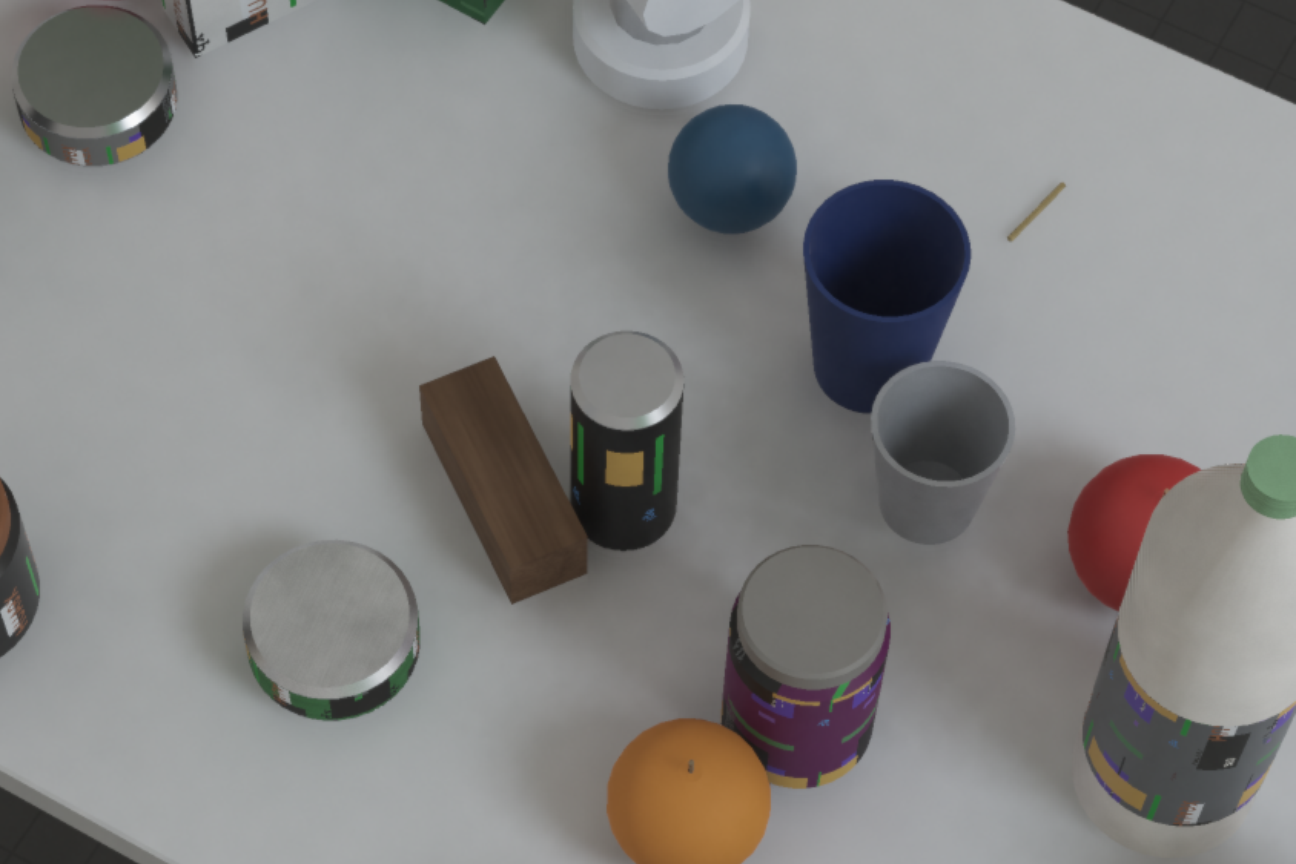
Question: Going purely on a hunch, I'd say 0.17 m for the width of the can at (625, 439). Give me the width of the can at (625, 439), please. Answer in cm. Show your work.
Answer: Distance ≈ 159.3 cm
Edges: (570, 440), (679, 440)
Size in pixels = 679 − 570 = 109 px
Focal length ≈ 3380 px
Physical size = distance × size in pixels ÷ focal length = 159.3 × 109 ÷ 3380 = 5.1 cm
